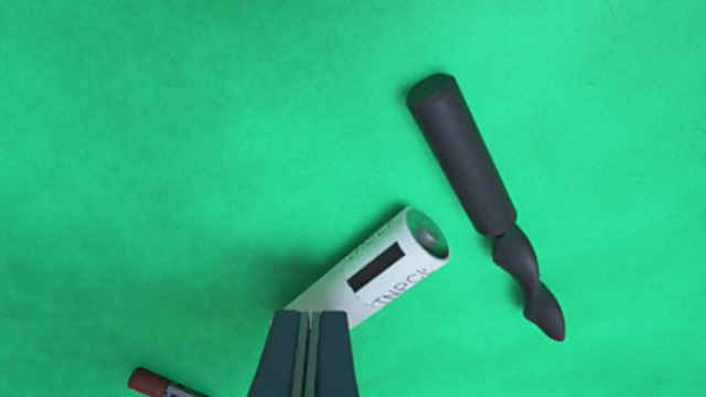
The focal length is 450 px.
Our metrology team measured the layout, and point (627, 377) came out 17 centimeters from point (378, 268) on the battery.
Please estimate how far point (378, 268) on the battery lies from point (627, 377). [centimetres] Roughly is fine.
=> 17
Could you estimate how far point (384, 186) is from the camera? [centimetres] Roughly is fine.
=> 16
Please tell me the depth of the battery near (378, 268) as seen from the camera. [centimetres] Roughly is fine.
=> 15
